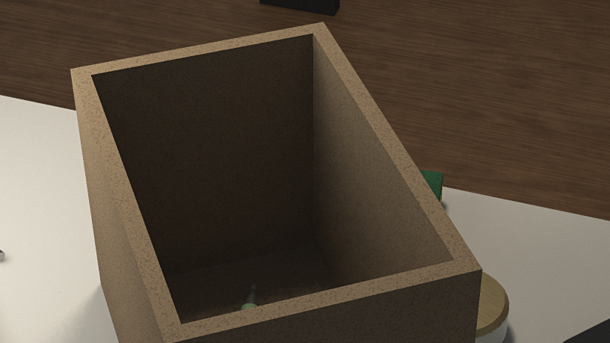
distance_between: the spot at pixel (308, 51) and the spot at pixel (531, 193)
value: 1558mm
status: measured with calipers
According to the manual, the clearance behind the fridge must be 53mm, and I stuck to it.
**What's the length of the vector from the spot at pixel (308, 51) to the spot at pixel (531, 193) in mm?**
1558

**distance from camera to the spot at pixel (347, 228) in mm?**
1044

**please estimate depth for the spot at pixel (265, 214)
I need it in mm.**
1122

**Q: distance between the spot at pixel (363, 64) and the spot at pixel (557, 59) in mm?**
420

